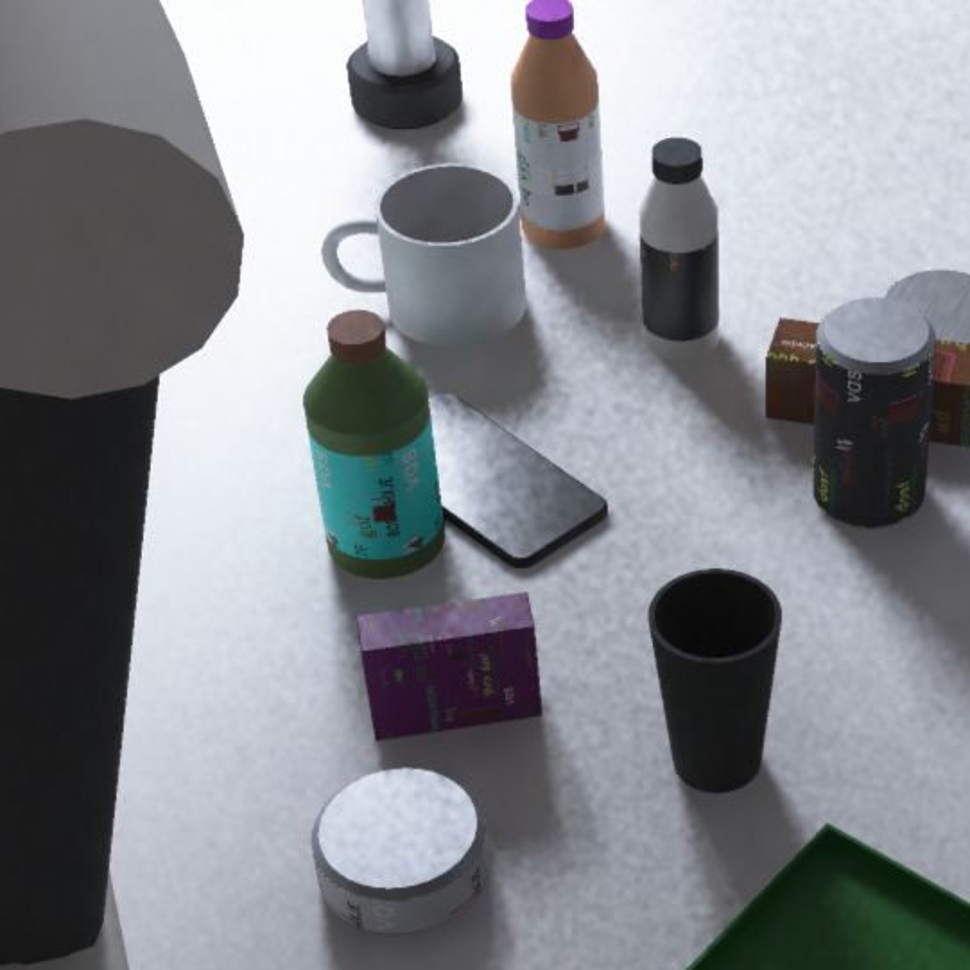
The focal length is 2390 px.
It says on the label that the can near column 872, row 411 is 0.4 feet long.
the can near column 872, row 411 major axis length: 0.4 feet
